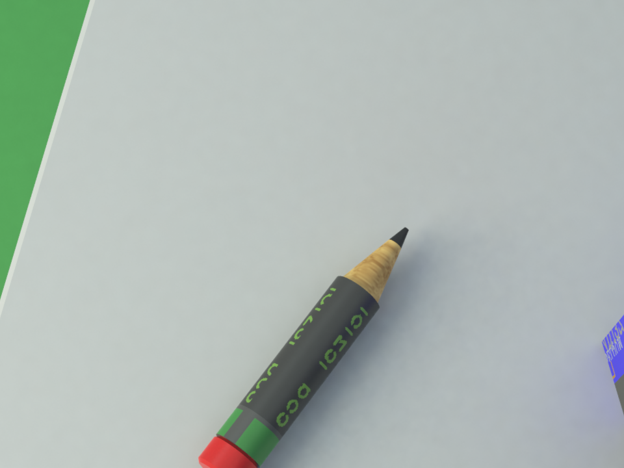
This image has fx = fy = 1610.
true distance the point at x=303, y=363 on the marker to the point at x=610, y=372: 9.4 centimeters.
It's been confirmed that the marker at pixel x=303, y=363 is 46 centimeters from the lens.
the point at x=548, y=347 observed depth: 48 centimeters.
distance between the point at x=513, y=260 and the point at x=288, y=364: 7.9 centimeters.
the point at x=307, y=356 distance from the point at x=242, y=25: 11.5 centimeters.
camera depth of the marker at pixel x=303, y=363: 46 centimeters.
